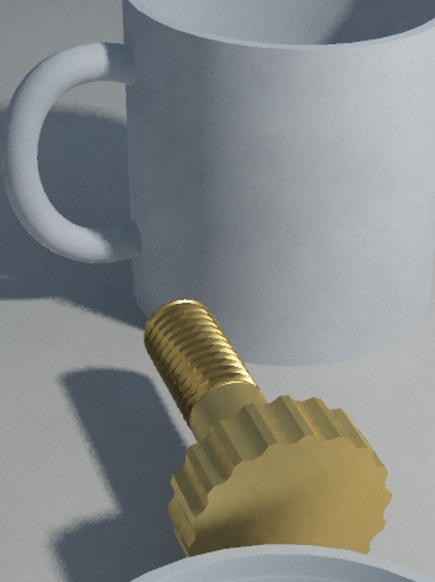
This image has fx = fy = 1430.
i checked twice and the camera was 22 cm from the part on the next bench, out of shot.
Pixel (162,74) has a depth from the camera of 38 cm.
